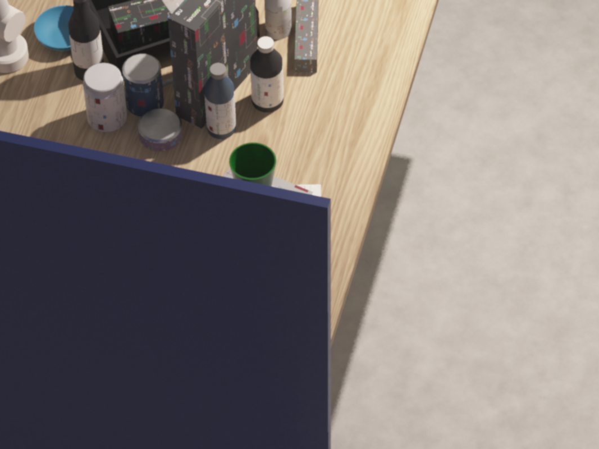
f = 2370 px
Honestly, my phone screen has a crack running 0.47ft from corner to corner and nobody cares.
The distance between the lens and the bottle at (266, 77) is 15ft.
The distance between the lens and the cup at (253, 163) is 14ft.
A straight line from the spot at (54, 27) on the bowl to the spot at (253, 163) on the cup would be 2ft long.
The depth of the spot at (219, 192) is 13ft.
